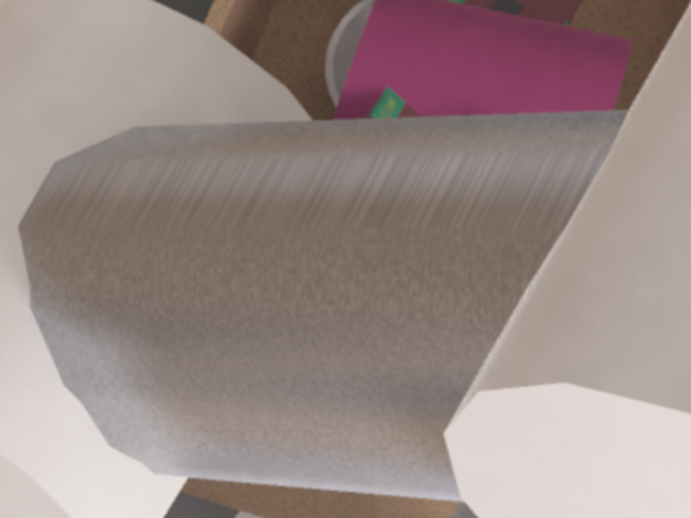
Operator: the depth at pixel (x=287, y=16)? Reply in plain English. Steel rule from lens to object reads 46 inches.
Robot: From what you told me, 46 inches.
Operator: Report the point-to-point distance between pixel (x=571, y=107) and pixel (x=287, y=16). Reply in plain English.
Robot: It comes to 6.9 inches.
